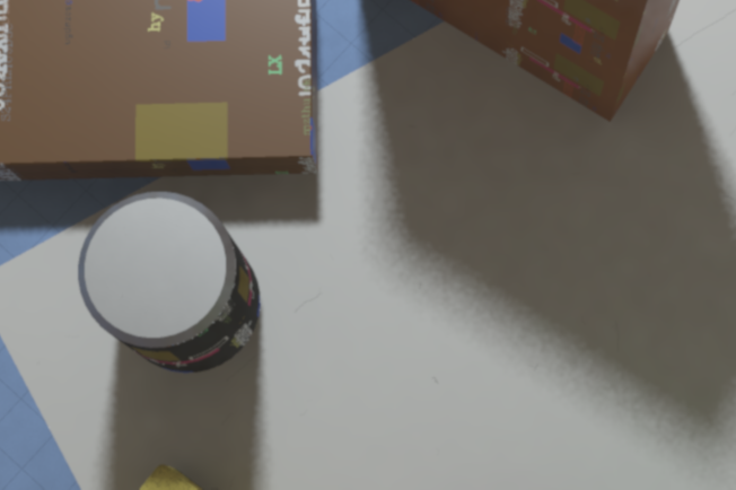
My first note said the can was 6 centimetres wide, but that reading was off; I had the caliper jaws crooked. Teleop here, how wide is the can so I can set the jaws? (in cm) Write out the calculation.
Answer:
Distance from the camera ≈ 83.2 cm
Edge pixels: (125, 344), (218, 219)
Span in pixels = sqrt((218 - 125)^2 + (344 - 219)^2) = 156 px
Focal length ≈ 1790 px
True span = distance from the camera * span in pixels / focal length = 83.2 * 156 / 1790 = 7.3 cm
